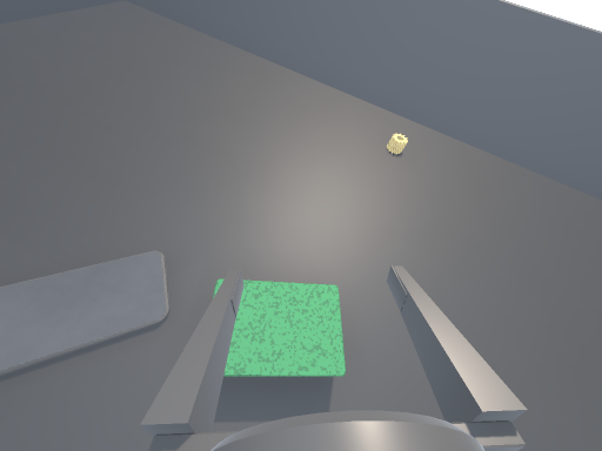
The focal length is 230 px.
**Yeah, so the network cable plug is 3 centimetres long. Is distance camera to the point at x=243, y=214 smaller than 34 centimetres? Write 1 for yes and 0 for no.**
1

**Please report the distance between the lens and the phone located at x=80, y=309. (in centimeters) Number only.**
19

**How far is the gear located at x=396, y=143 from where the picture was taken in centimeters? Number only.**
38

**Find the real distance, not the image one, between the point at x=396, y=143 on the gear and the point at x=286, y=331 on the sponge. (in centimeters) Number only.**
34

